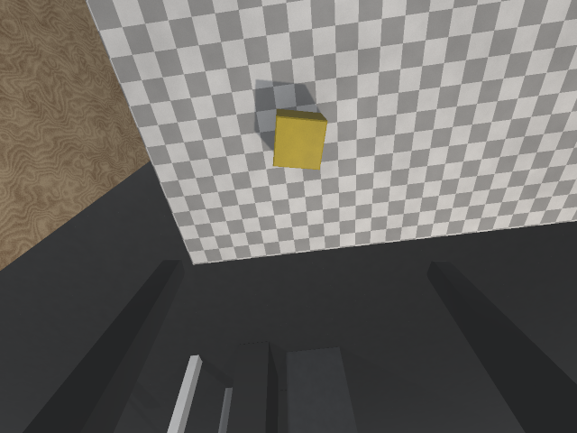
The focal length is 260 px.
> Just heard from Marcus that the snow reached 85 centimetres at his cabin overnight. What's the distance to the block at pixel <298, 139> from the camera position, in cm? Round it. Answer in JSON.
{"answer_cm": 23}
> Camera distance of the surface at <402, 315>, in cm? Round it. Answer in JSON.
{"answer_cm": 176}
